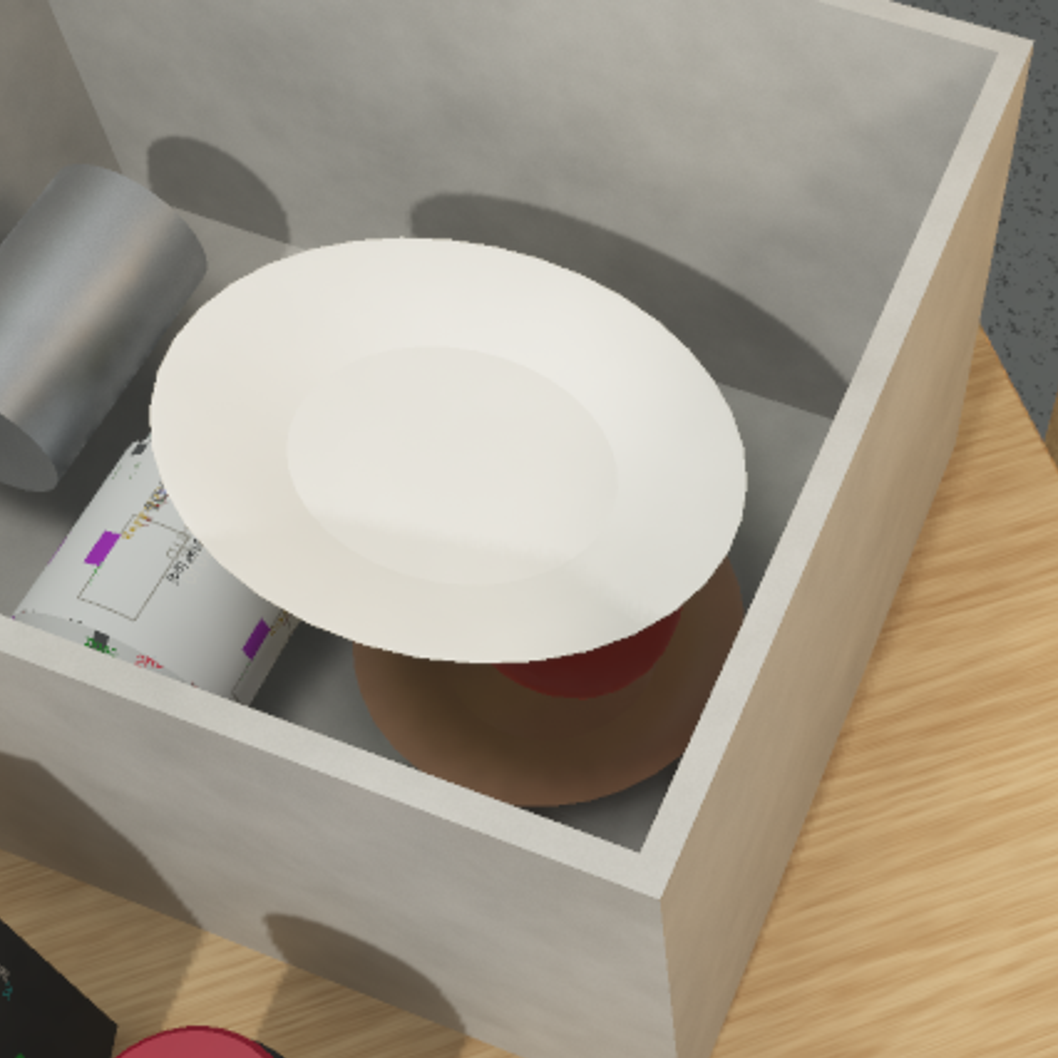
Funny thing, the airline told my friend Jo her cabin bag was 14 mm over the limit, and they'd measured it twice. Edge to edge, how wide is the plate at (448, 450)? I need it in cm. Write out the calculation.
Distance from the camera ≈ 54.6 cm
Edge pixels: (155, 385), (741, 515)
Apparent span = √((741 - 155)² + (515 - 385)²) = 600 px
Focal length ≈ 1730 px
Real span = distance from the camera × apparent span / focal length = 54.6 × 600 / 1730 = 18.9 cm
